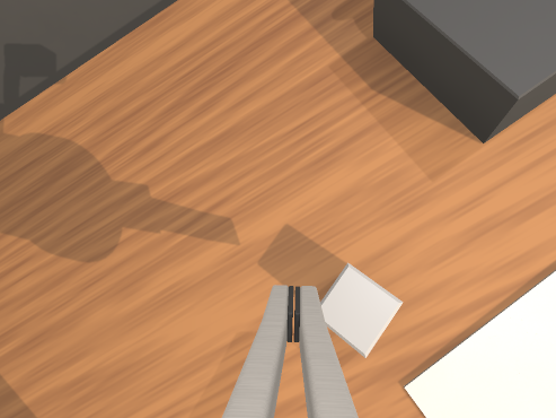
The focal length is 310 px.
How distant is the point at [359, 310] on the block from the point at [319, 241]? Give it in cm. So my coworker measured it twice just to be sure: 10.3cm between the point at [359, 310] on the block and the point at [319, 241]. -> 10.3cm
